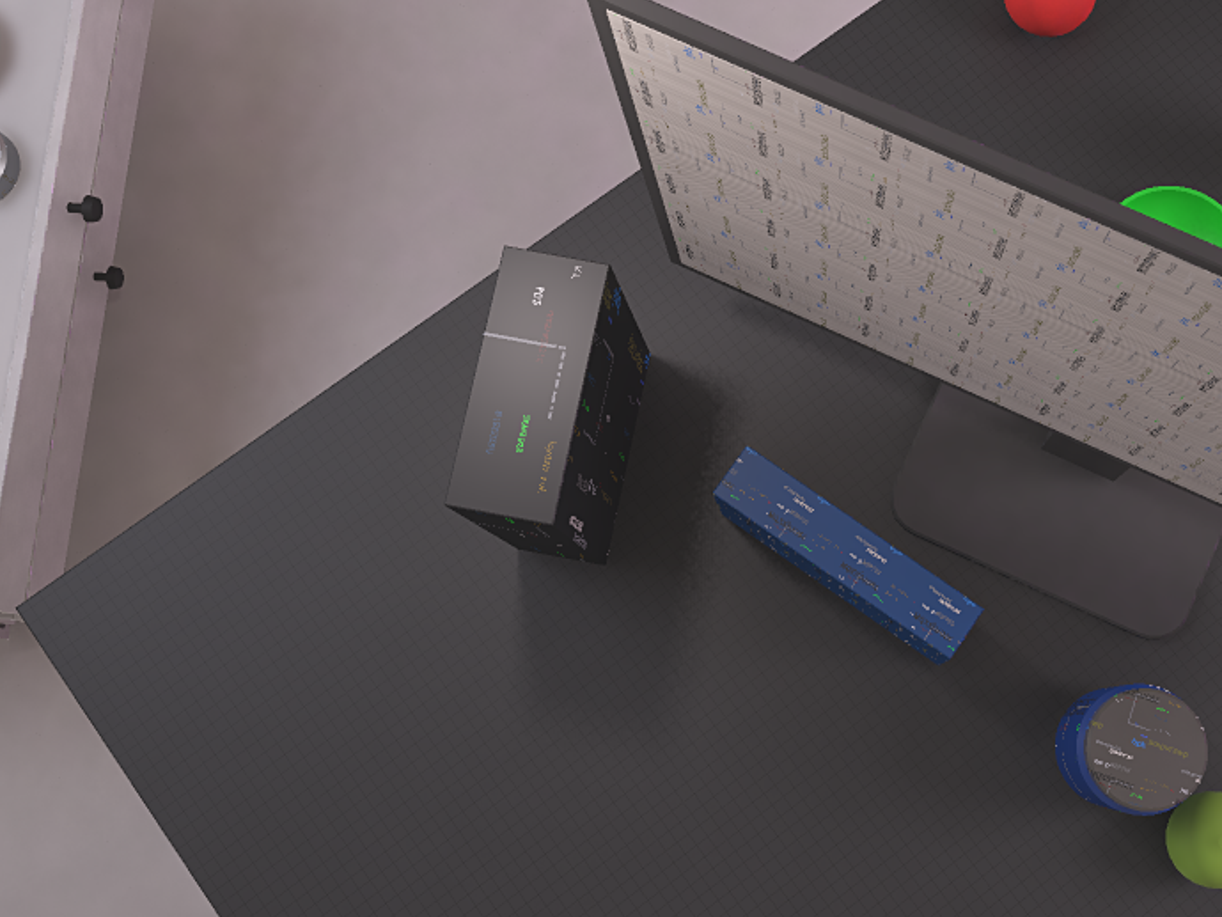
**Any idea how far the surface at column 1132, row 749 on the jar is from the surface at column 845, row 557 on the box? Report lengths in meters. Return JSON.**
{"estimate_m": 0.21}

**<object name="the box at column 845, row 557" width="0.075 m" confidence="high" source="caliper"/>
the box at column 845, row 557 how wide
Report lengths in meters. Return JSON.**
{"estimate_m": 0.075}

